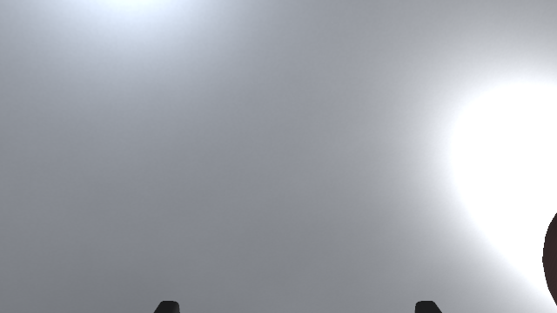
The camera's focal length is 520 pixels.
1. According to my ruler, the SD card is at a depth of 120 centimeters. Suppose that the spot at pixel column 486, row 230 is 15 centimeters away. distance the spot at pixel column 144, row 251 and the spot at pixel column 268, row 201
I get 3.2 centimeters.
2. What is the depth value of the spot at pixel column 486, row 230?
I'll go with the given 15 centimeters.
